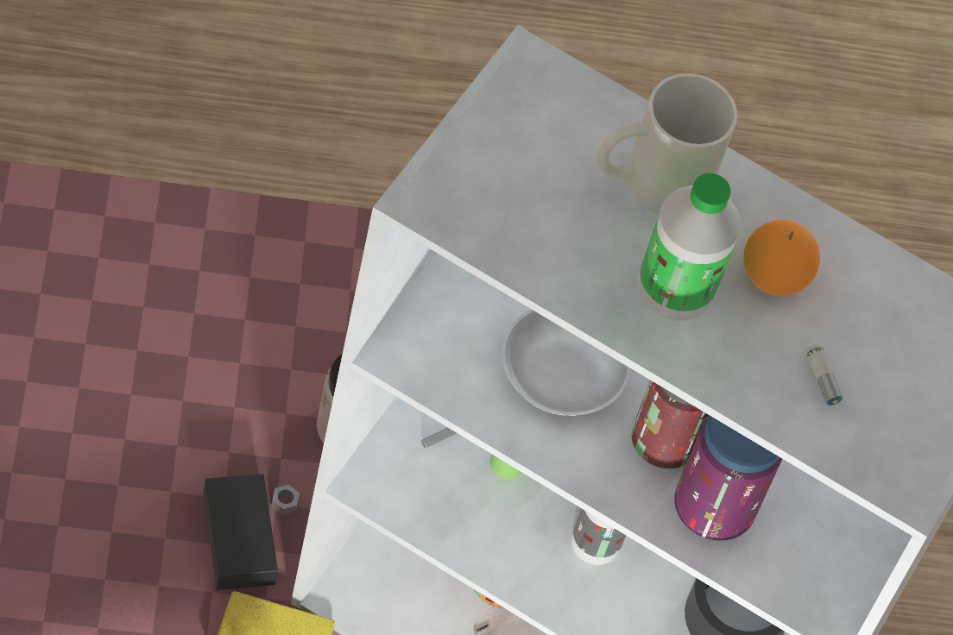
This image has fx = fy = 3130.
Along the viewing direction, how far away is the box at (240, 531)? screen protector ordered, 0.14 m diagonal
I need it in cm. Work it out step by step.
Physical size: about 11.7 cm
Opposite edges: (233, 476), (247, 586)
Size in the image = sqrt((247 - 233)^2 + (586 - 476)^2) = 111 px
Distance = focal length * physical size / size in the image = 3130 * 11.7 / 111 = 329.9 cm
